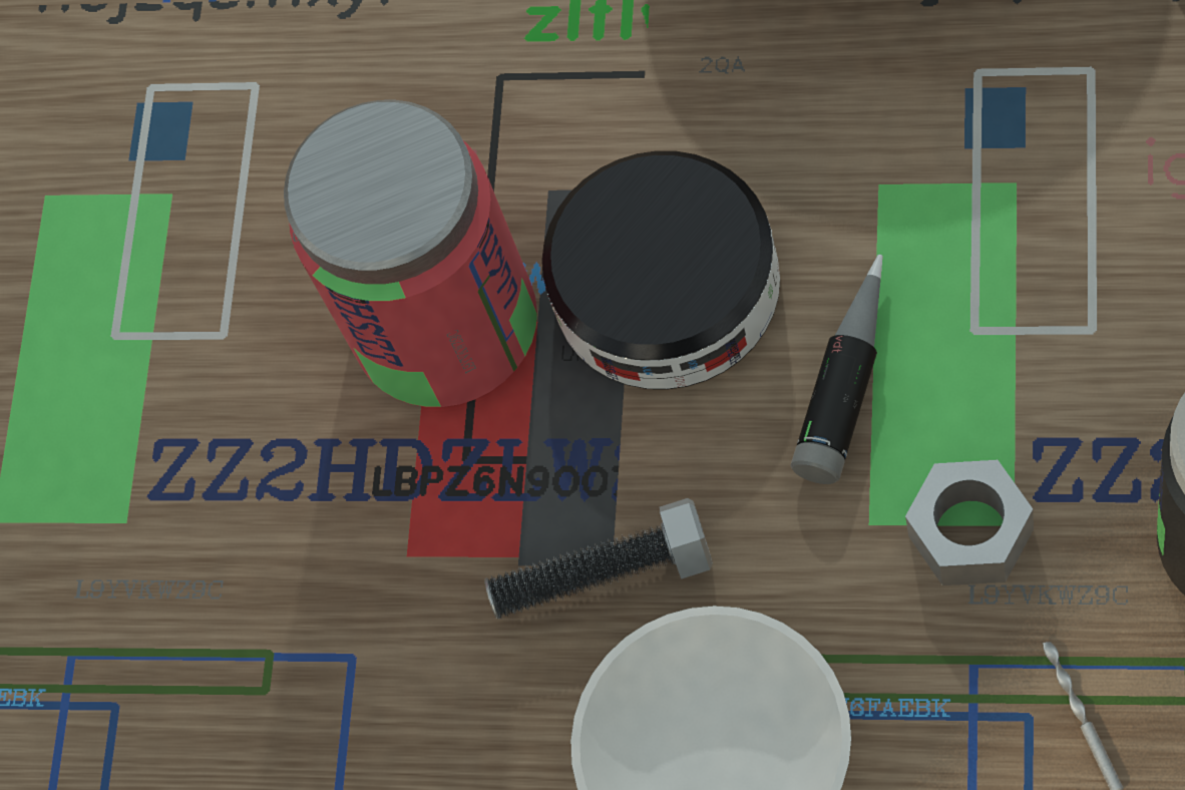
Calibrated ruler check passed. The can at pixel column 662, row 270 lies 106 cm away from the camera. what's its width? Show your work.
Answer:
Distance = 106.0 cm (as stated)
Opposite edges: (551, 304), (772, 236)
Apparent size = √((772 − 551)² + (304 − 236)²) = 231 px
Focal length ≈ 2840 px
Physical size = distance × apparent size / focal length = 106.0 × 231 / 2840 = 8.6 cm
